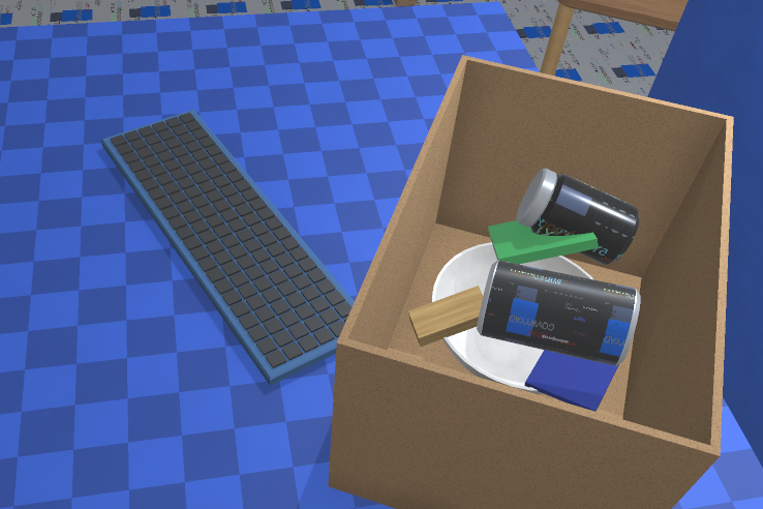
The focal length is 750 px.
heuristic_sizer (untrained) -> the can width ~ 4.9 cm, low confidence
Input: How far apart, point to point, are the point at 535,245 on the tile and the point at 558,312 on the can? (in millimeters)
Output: roughly 145 mm
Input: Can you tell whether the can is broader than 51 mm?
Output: yes
